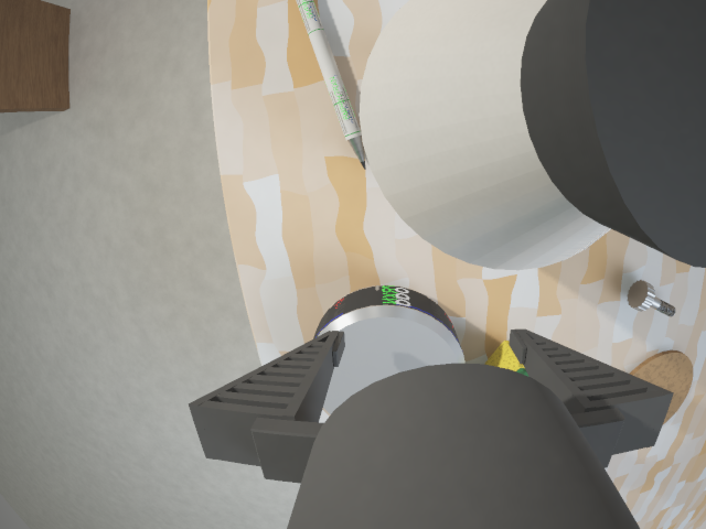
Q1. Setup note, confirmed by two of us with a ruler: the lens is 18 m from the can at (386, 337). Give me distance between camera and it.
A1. That 18 m doesn't fit this picture. I'd estimate 17.8 centimeters.

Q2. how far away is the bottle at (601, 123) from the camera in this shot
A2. around 1.9 centimeters

